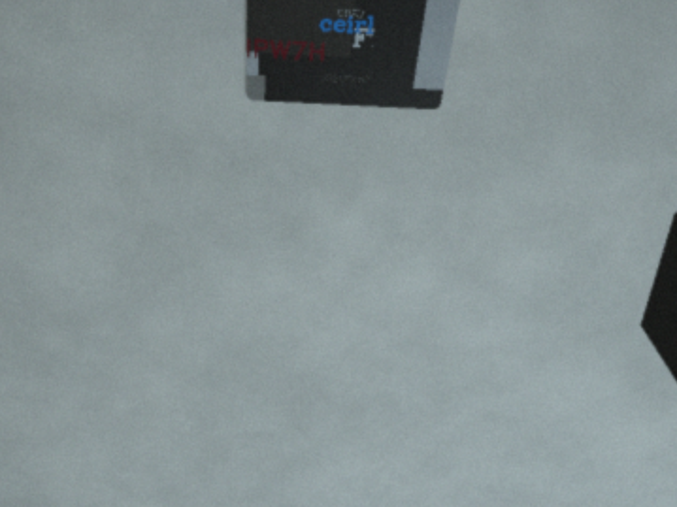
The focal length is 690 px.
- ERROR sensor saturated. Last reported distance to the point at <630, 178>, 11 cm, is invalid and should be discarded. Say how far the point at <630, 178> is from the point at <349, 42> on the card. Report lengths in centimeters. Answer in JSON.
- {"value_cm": 15}
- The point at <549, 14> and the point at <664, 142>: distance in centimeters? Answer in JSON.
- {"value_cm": 9}
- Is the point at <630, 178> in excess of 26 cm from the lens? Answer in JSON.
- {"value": true}
